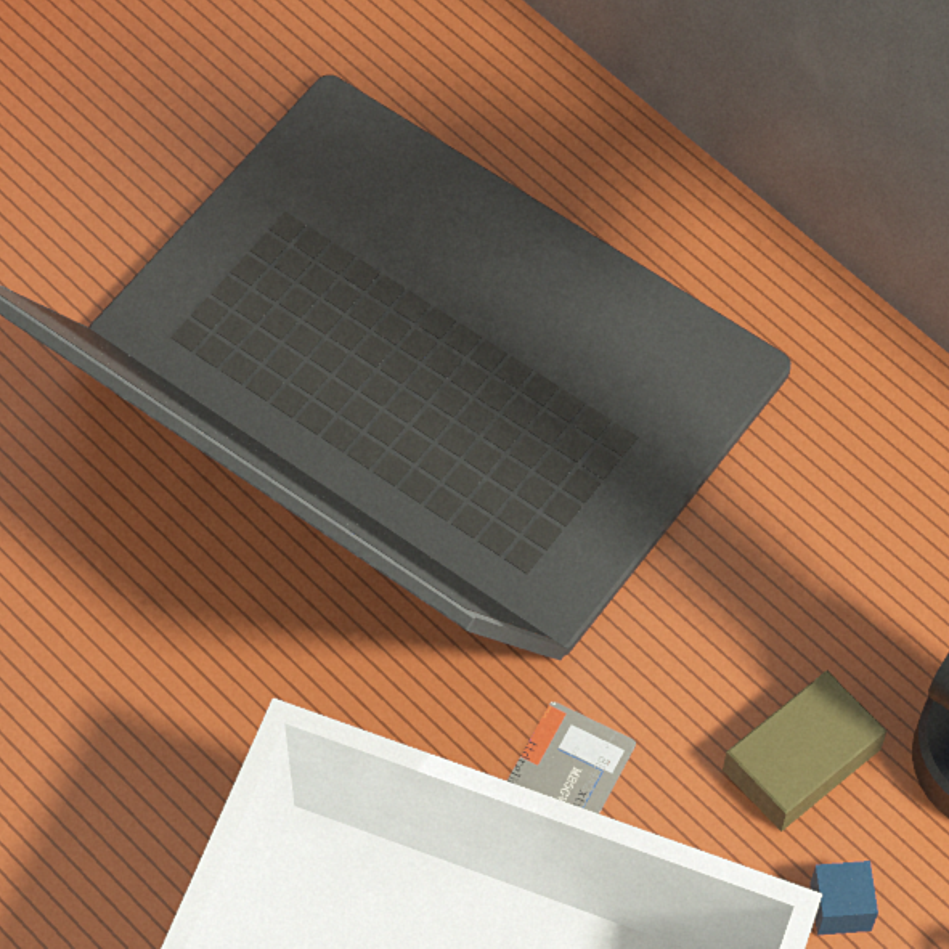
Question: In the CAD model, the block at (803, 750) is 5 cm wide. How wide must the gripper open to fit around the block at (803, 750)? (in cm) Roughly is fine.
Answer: 5

